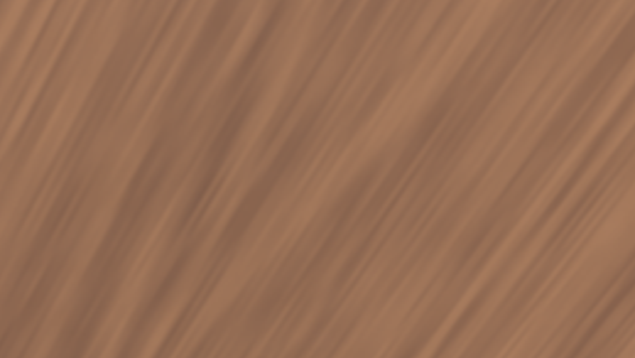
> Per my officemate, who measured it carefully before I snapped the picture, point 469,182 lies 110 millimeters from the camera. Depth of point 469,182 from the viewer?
110 millimeters
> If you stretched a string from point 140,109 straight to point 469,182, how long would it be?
29 millimeters
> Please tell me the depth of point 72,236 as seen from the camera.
109 millimeters
